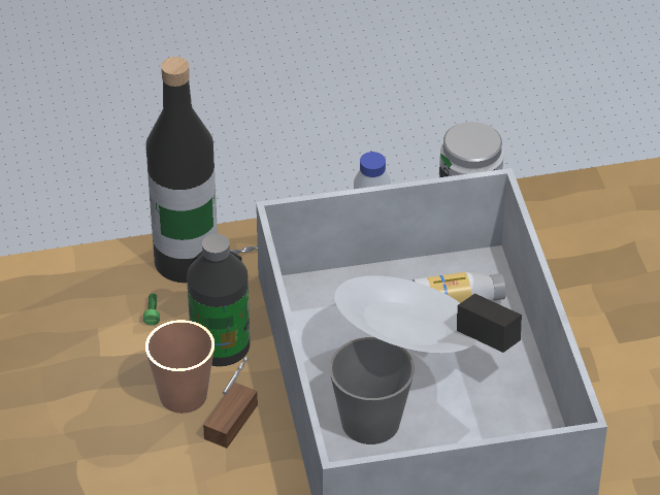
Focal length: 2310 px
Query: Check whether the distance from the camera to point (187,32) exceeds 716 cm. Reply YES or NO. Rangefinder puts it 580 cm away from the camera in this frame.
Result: NO
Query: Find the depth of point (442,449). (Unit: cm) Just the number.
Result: 323
